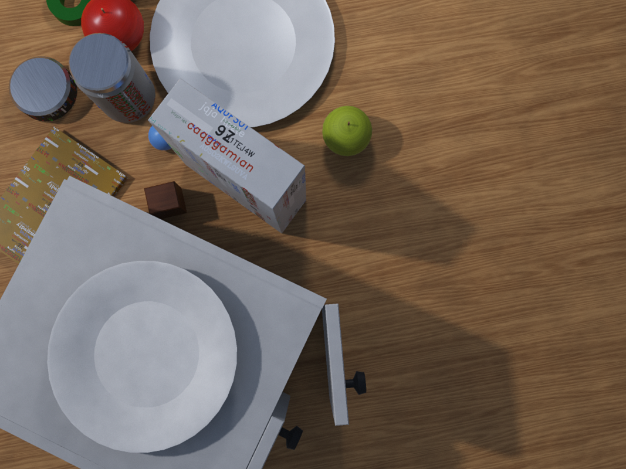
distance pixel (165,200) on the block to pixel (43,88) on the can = 236 mm
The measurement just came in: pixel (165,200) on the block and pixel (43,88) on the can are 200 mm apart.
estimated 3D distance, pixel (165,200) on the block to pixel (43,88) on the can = 200 mm
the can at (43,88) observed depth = 760 mm
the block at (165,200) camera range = 731 mm
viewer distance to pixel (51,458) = 740 mm
